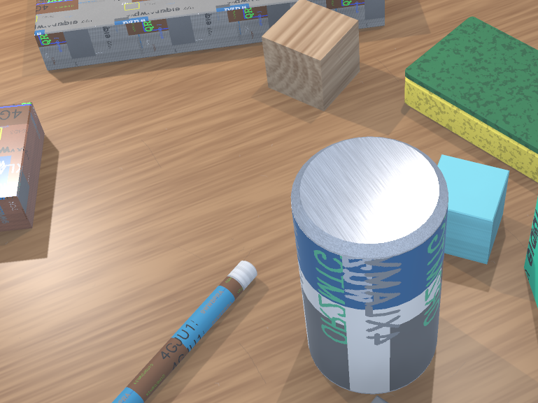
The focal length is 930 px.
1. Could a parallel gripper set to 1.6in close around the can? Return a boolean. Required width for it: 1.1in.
false
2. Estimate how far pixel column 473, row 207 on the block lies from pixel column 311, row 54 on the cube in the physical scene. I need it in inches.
~5.7in
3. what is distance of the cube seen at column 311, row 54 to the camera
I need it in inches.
~22in
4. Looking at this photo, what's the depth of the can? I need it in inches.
~14.6in
